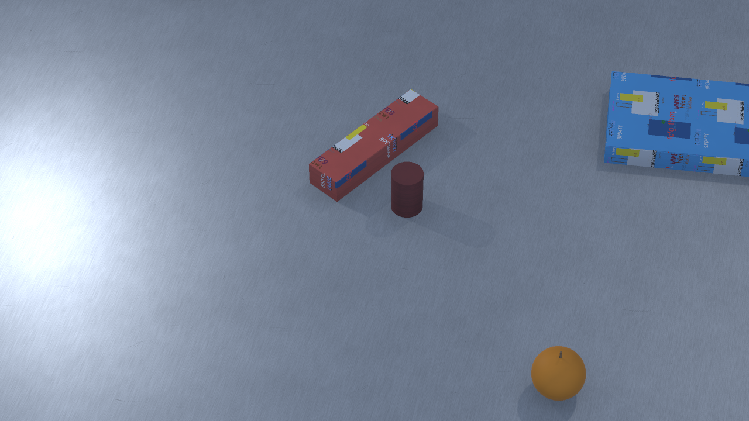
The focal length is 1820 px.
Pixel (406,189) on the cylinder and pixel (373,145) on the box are 0.1 metres apart.
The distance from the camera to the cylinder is 2.18 metres.
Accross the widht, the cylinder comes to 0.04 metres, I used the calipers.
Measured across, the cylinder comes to 0.04 metres.
